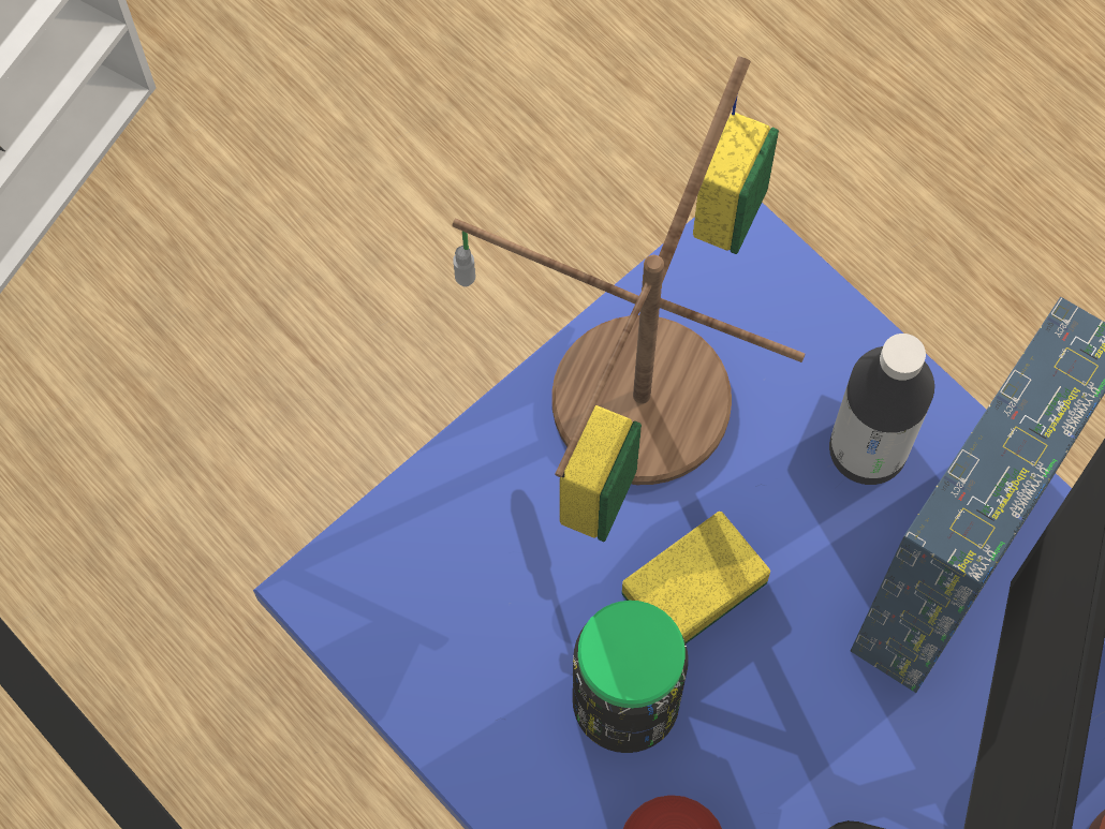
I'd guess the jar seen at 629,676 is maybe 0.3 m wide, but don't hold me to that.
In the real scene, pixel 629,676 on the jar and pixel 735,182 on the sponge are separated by 0.35 m, point to point.
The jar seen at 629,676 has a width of 0.08 m.
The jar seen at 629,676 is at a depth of 1.43 m.
